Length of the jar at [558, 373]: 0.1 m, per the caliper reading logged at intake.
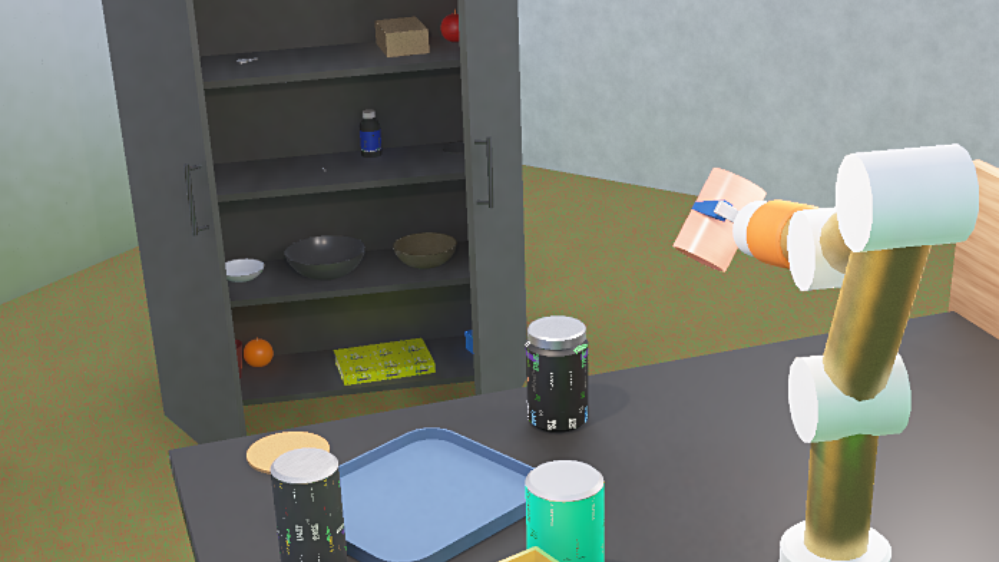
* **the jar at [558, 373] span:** 0.1 m
